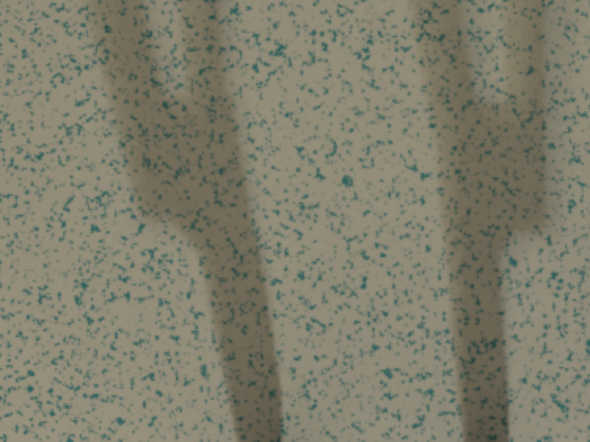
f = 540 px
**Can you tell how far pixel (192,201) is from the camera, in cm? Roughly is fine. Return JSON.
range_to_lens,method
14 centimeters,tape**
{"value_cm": 14}

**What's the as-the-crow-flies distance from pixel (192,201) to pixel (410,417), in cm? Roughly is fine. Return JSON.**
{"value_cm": 8}

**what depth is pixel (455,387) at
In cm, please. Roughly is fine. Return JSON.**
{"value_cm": 13}

